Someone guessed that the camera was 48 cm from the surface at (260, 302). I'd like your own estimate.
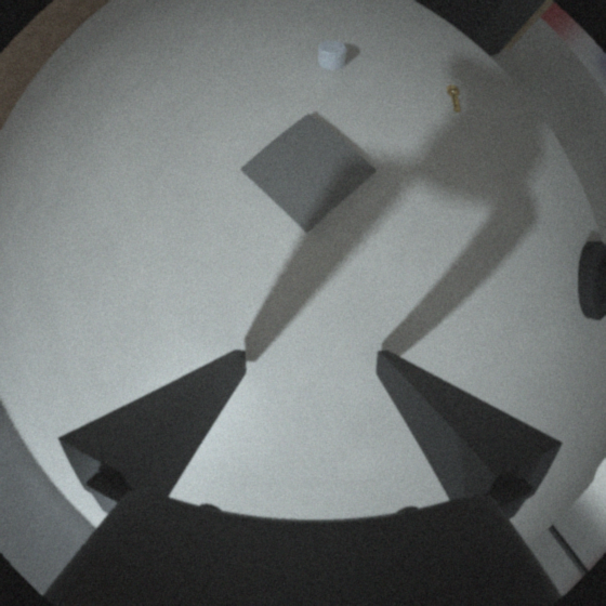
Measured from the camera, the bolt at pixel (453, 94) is 12 cm away.
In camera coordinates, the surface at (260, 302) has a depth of 16 cm.
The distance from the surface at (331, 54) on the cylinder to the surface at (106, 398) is 36 cm.
